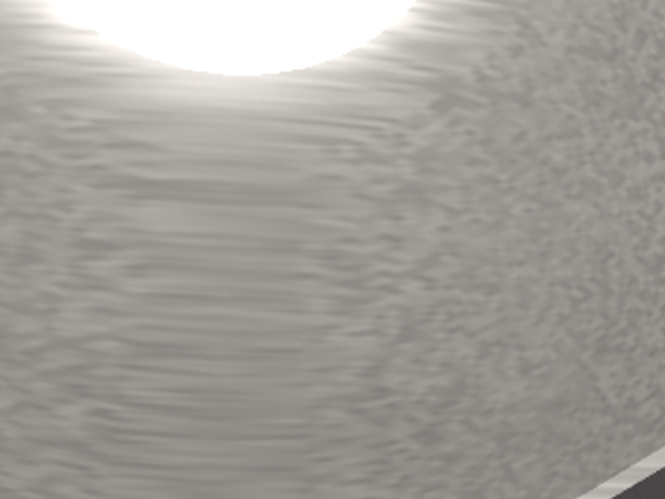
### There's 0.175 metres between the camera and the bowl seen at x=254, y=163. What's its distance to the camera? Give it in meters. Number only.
0.175

